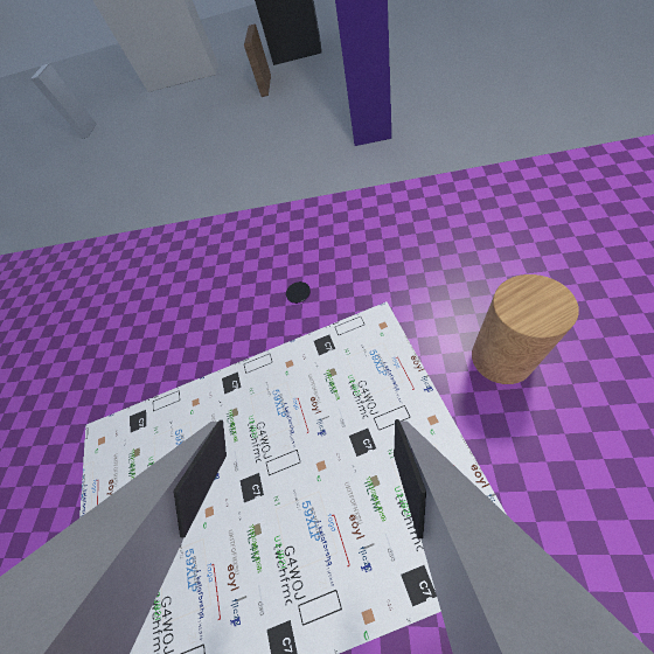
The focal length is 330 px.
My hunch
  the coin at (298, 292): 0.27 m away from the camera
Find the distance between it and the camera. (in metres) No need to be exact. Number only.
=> 0.33
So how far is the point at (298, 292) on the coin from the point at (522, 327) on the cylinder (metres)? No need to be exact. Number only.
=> 0.2
